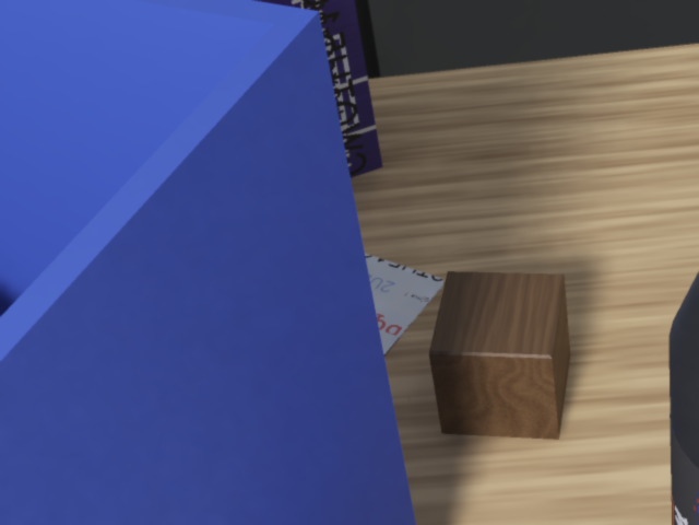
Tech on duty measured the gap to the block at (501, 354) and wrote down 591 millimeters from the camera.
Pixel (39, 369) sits 329 millimeters from the camera.
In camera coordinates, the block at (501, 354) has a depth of 591 millimeters.
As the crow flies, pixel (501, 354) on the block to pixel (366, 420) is 122 millimeters.
